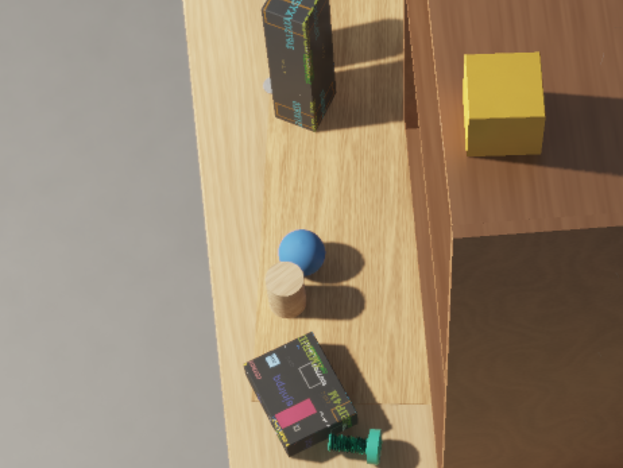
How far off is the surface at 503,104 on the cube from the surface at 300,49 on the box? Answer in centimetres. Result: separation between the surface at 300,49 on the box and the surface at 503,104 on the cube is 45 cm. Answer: 45
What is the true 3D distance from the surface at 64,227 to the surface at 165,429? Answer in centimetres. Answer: 27.4
